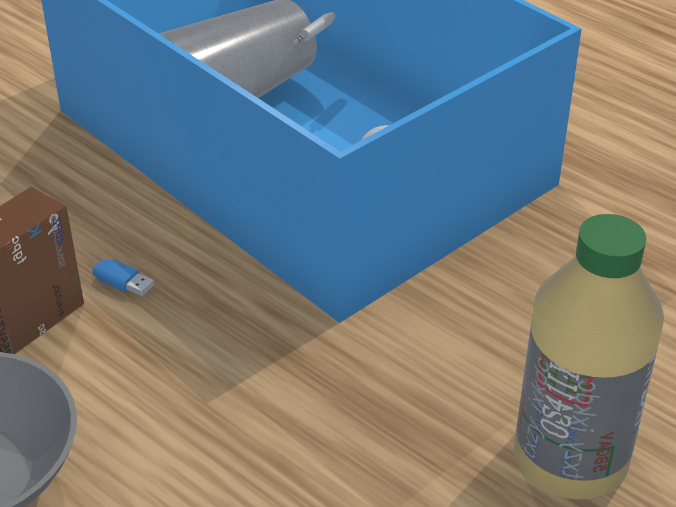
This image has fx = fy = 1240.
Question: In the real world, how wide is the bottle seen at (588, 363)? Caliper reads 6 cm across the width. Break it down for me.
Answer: Real size = 6.0 cm (given)
So the width is 6.0 cm.
